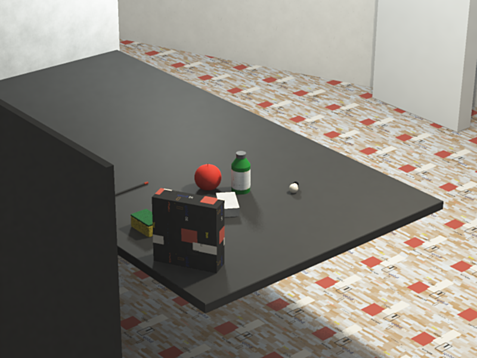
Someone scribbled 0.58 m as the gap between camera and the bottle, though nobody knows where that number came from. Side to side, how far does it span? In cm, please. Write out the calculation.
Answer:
Distance from the camera ≈ 354.7 cm
Endpoints: (231, 172), (250, 172)
Span in pixels = 250 − 231 = 19 px
Focal length ≈ 1180 px
Actual span = distance from the camera × span in pixels / focal length = 354.7 × 19 / 1180 = 5.7 cm
